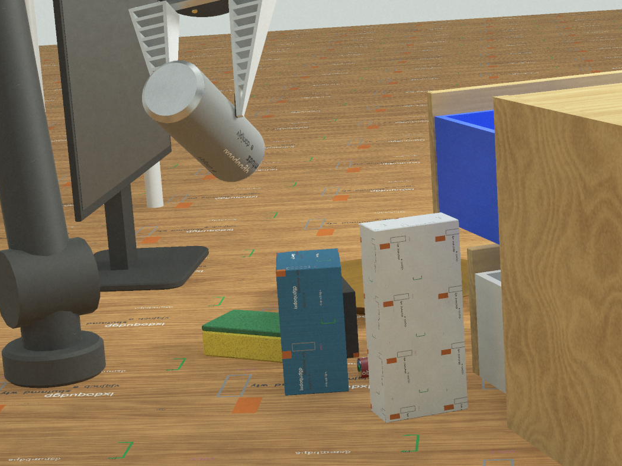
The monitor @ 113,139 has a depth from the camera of 2015 mm.
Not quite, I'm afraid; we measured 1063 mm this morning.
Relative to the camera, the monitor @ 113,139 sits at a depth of 1063 mm.
